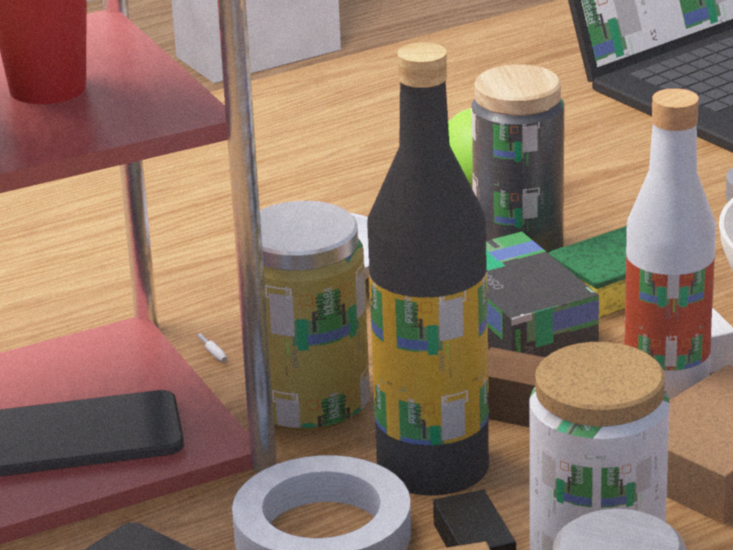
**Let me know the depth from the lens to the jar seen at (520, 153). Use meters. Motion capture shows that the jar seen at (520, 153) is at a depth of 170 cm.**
1.7 m

